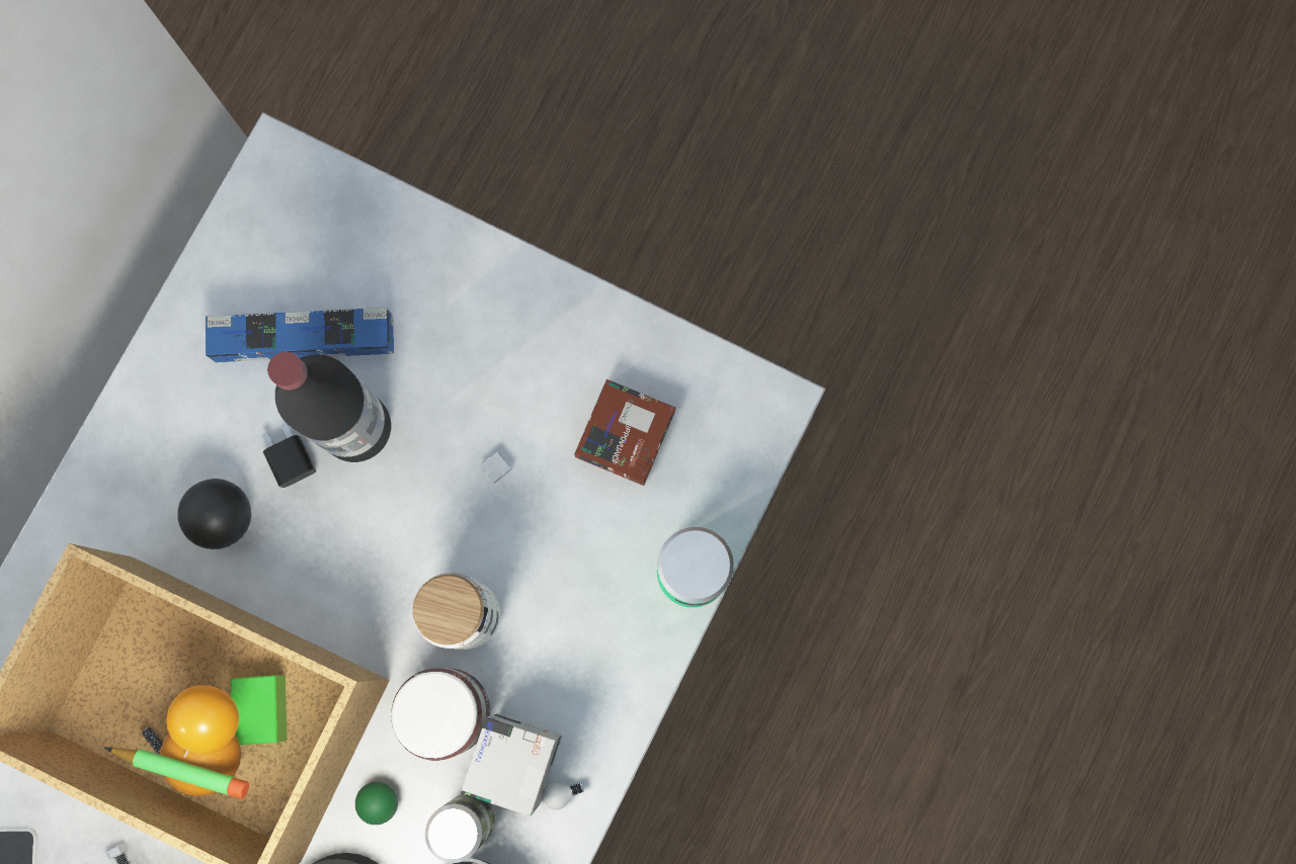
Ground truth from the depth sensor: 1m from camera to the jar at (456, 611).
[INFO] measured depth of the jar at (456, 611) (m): 1
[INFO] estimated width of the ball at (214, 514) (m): 0.05
